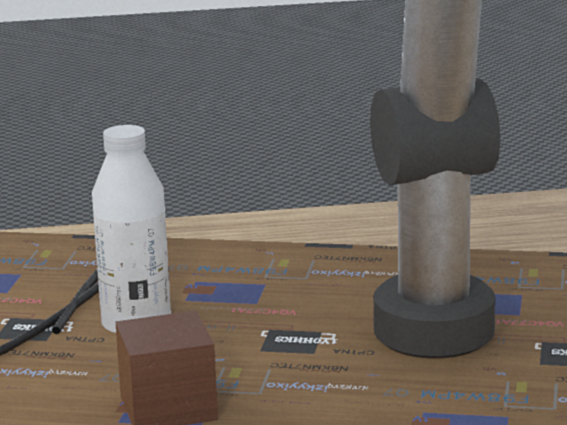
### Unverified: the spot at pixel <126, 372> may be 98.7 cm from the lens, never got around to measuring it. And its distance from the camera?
~116 cm.

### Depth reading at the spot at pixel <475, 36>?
~117.4 cm.

